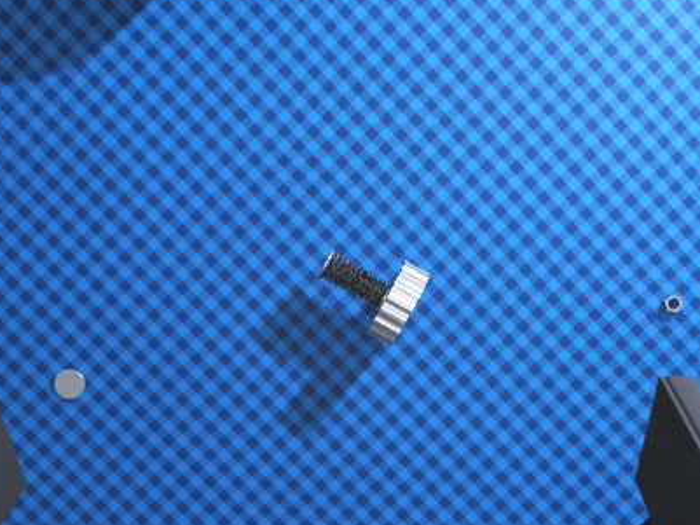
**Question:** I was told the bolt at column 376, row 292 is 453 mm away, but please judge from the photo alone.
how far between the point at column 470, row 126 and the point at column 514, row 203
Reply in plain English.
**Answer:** Straight line: 53 mm.

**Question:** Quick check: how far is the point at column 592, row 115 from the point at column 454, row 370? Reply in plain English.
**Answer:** Straight line: 173 mm.

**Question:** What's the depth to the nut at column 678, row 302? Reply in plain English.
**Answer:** Roughly 418 mm from the viewpoint.

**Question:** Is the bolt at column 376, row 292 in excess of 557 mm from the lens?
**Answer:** No.

